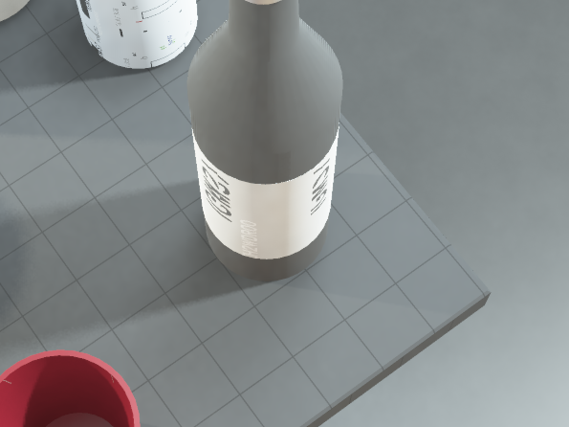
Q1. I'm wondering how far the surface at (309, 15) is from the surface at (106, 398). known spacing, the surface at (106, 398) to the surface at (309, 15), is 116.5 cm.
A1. 116.5 cm

